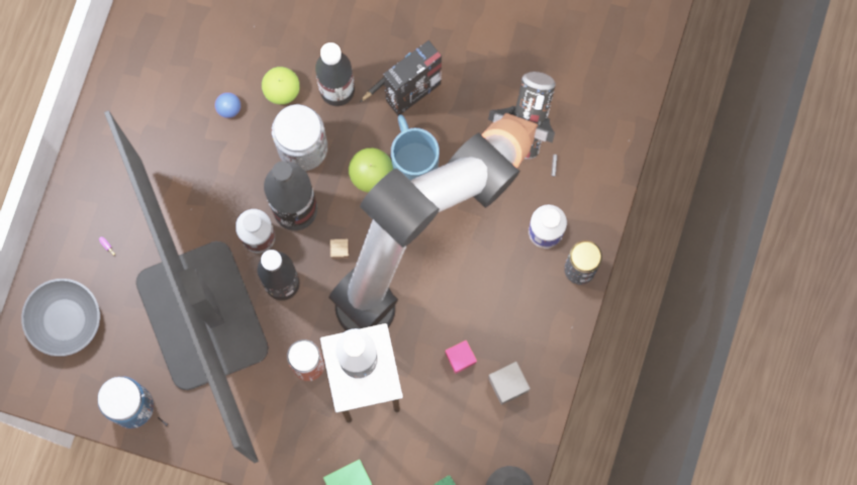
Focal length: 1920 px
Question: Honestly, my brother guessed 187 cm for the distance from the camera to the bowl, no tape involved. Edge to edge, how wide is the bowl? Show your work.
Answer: Depth ≈ 319.8 cm
Edges: (21, 317), (98, 317)
Size in pixels = 98 - 21 = 77 px
Physical size = depth · size in pixels / focal length = 319.8 · 77 / 1920 = 12.8 cm
